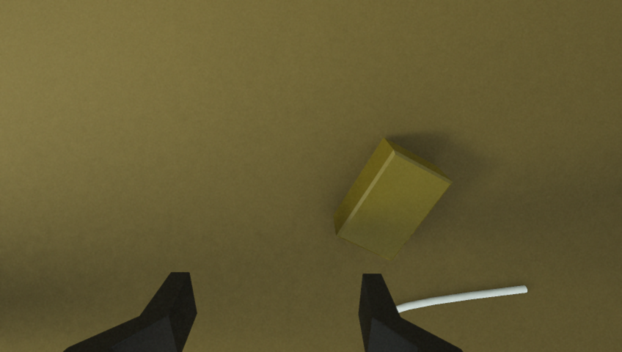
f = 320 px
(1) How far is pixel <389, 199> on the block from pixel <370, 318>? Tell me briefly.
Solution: The direct distance between pixel <389, 199> on the block and pixel <370, 318> works out to 5.4 centimetres.
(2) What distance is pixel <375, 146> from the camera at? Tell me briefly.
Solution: Along the camera's viewing axis, pixel <375, 146> is 14.9 centimetres out.
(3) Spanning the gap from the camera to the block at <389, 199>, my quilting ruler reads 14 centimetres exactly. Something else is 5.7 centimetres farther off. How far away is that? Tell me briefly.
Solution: It works out to 19.7 centimetres.
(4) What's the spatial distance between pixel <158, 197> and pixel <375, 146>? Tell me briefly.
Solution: Going straight from pixel <158, 197> to pixel <375, 146> covers 11.3 centimetres.
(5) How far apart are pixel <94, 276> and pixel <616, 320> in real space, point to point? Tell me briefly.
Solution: Going straight from pixel <94, 276> to pixel <616, 320> covers 31.8 centimetres.
